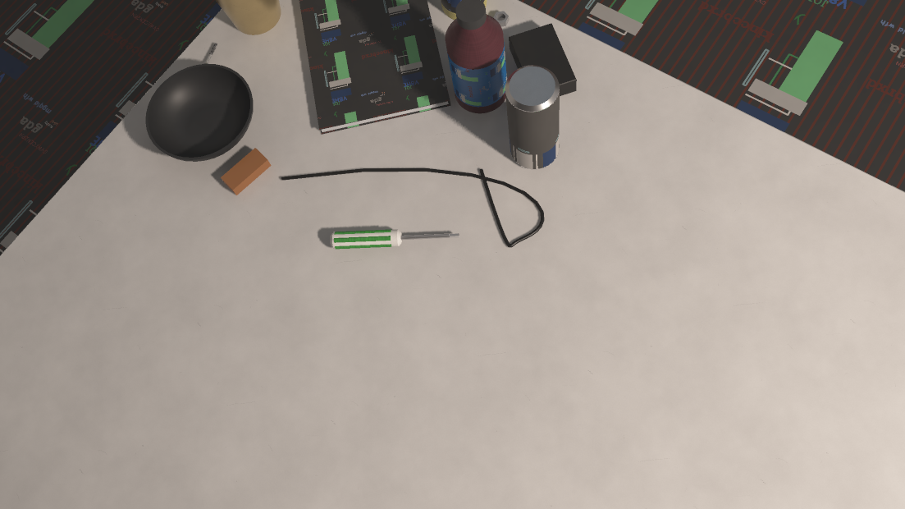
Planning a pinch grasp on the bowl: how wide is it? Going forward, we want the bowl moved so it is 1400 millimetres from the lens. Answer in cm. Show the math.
Distance from the camera ~ 111.3 cm
Opposite edges: (146, 112), (252, 112)
Apparent span = 252 - 146 = 106 px
Focal length ~ 970 px
True span = distance from the camera * apparent span / focal length = 111.3 * 106 / 970 = 12.2 cm
